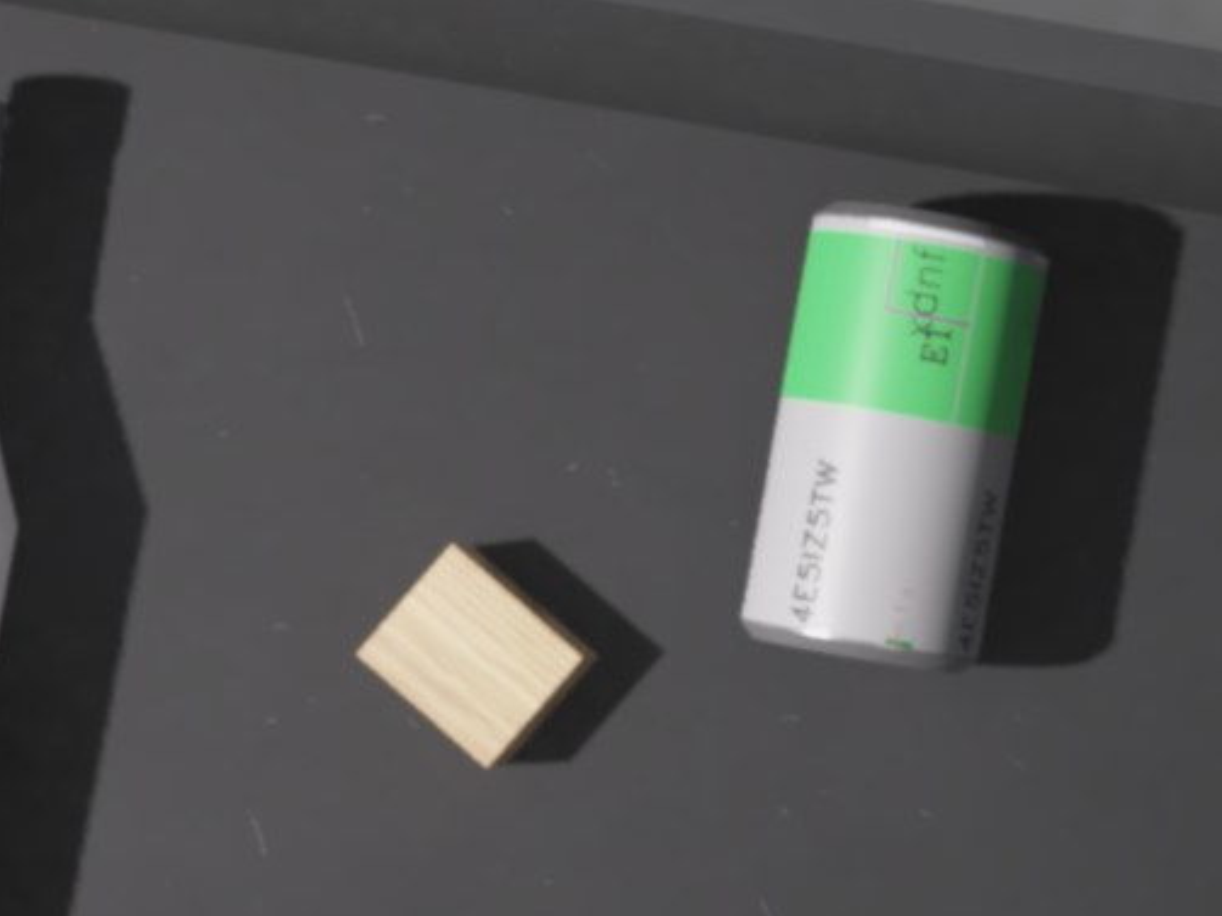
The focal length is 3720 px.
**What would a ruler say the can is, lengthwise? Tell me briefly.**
I'd put the can at 5in.

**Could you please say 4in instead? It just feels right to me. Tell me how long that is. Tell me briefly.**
Maybe 5in.

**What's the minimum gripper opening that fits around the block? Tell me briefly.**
Around 2in across.

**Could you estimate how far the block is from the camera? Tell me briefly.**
The block sits about 41in away.

